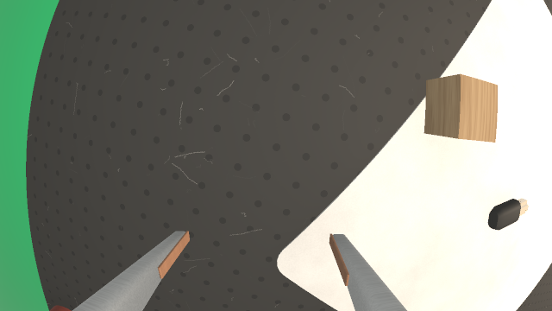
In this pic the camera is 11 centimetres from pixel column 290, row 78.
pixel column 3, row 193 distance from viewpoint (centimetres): 73.2
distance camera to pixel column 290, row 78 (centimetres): 11
